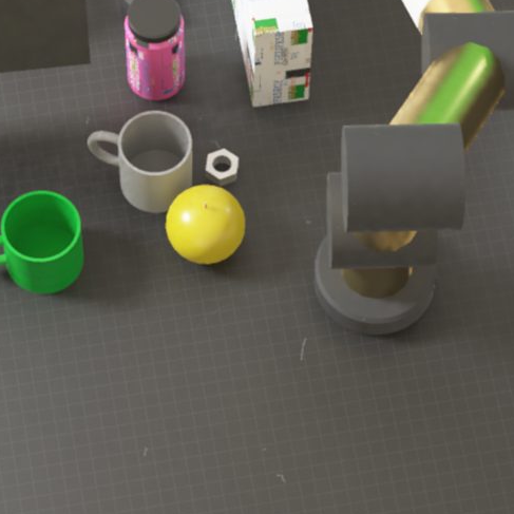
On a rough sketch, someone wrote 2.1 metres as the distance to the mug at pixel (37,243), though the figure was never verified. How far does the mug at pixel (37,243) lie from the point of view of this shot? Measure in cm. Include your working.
True size ~ 9.3 cm
Opposite edges: (2, 221), (83, 262)
Size in pixels = sqrt((83 - 2)**2 + (262 - 221)**2) = 91 px
Focal length ~ 2770 px
Depth = focal length * true size / size in pixels = 2770 * 9.3 / 91 = 283.1 cm
